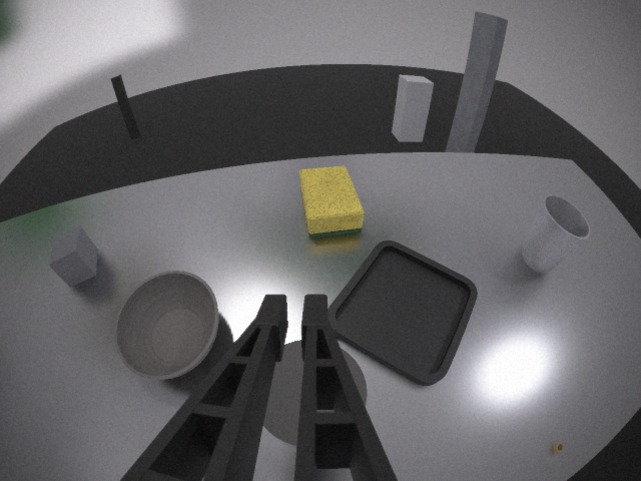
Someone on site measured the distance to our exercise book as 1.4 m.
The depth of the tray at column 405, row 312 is 0.25 m.
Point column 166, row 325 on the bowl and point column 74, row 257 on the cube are 0.16 m apart.
